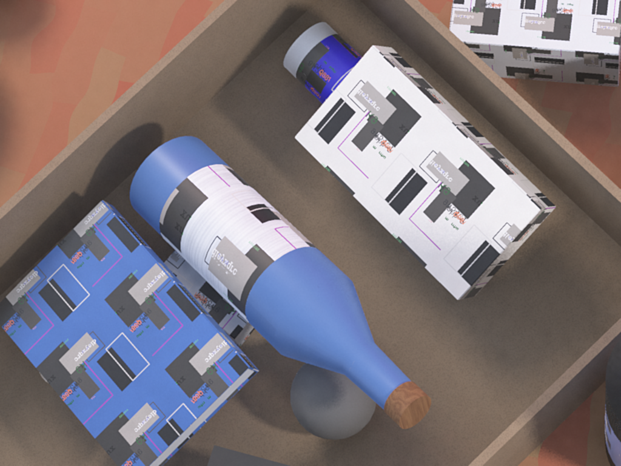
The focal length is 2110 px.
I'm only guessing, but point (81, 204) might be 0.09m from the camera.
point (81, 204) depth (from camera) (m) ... 1.7
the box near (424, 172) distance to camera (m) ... 1.61
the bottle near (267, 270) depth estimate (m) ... 1.55
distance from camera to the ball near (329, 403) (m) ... 1.59
